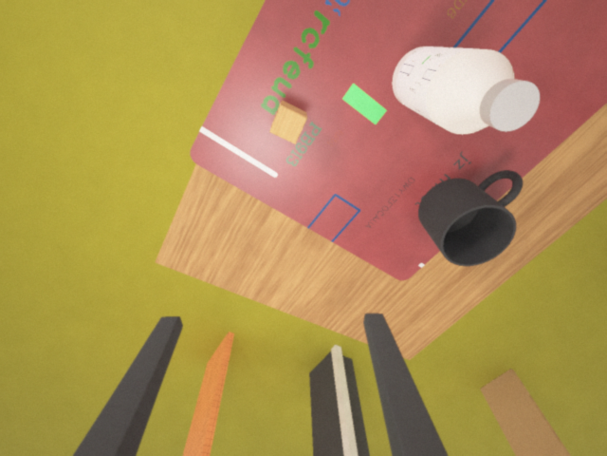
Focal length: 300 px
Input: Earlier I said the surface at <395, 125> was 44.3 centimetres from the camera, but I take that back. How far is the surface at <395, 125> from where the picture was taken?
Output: 36 centimetres
